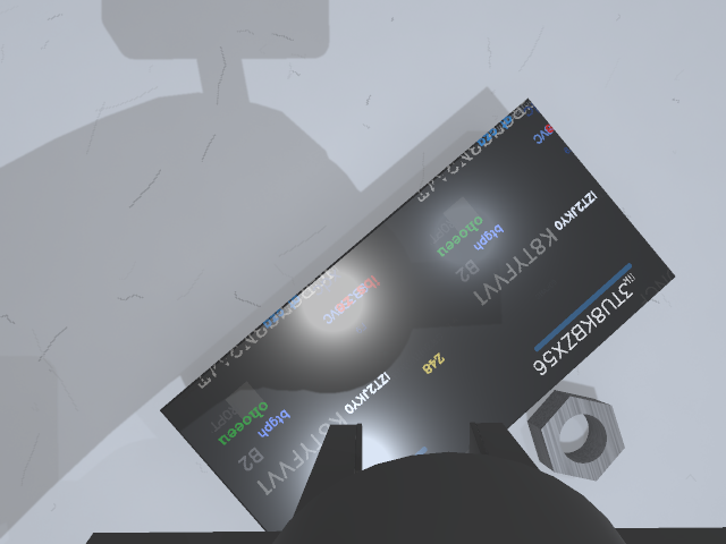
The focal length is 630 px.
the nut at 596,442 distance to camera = 0.27 meters
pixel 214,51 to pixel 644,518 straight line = 0.28 meters
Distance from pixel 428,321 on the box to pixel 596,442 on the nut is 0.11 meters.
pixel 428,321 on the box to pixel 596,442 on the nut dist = 0.11 meters
